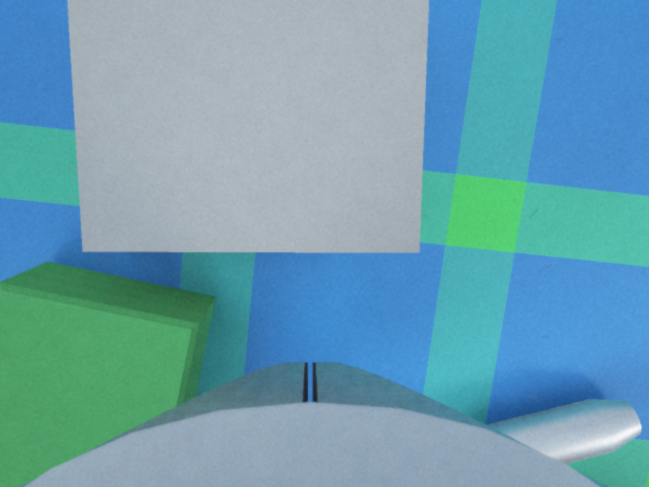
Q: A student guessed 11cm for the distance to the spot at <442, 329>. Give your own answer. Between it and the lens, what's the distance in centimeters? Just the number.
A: 12.5
